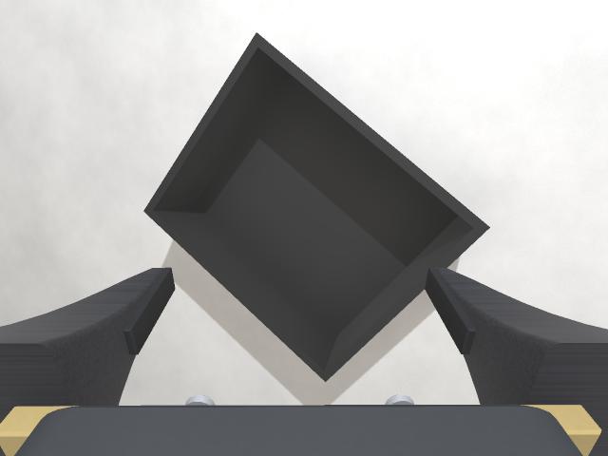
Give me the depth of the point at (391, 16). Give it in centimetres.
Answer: 22.3
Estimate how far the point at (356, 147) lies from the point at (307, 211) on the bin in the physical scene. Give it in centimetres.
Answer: 5.8
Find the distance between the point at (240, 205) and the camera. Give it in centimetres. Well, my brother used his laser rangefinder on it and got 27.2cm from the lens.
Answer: 27.2
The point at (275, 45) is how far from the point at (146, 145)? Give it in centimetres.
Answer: 13.5
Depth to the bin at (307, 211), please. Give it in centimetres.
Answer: 25.8
